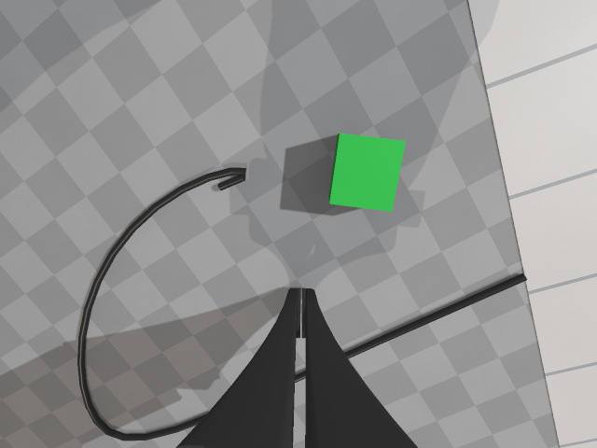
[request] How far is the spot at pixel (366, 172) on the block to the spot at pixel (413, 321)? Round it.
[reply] Straight line: 0.09 m.
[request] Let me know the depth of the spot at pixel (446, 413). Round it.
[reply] Maybe 0.17 m.
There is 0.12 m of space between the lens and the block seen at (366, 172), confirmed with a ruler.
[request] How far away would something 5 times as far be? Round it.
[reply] It works out to 0.6 m.
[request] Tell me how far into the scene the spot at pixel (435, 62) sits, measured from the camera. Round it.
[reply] It's 0.12 m away.
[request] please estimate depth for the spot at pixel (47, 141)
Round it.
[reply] 0.14 m from the camera.
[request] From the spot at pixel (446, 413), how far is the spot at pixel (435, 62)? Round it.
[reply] I get 0.18 m.
